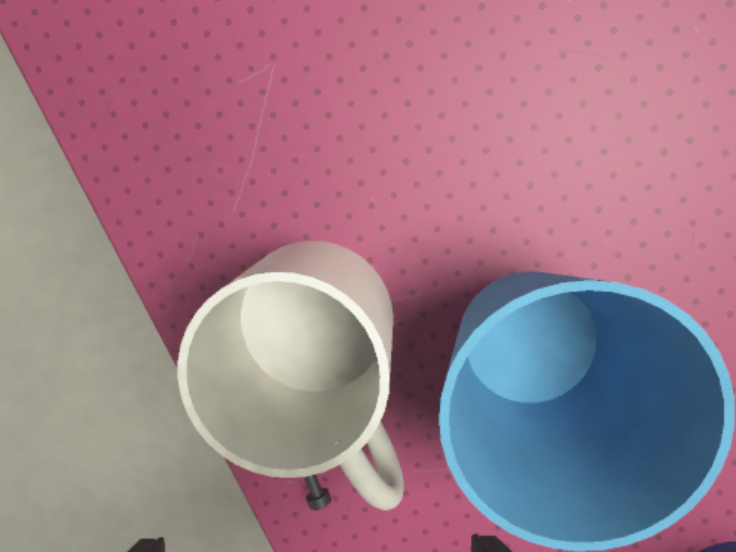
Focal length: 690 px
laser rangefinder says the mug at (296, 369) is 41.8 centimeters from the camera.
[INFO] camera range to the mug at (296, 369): 41.8 centimeters
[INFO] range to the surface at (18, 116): 157.2 centimeters
